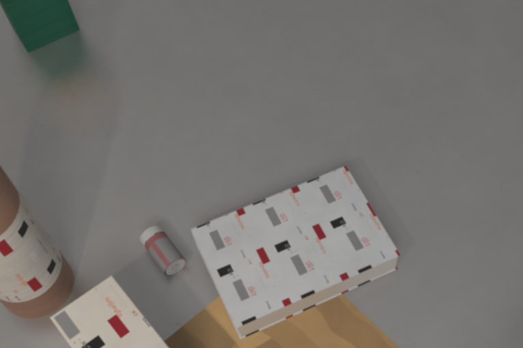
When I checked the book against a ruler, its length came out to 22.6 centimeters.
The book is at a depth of 91.5 centimeters.
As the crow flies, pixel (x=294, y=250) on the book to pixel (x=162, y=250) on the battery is 17.1 centimeters.
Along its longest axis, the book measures 22.6 centimeters.
